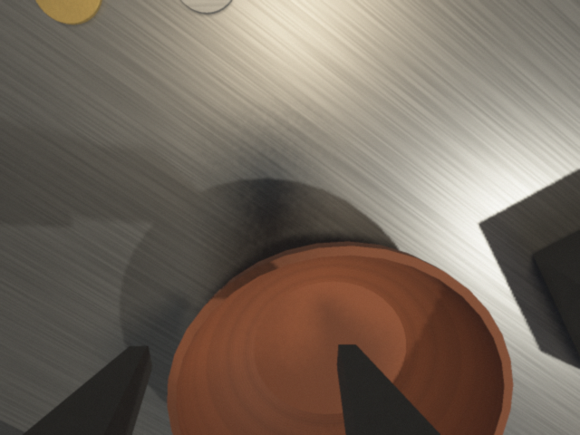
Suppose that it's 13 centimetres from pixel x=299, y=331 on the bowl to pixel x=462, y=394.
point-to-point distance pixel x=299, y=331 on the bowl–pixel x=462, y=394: 13 centimetres
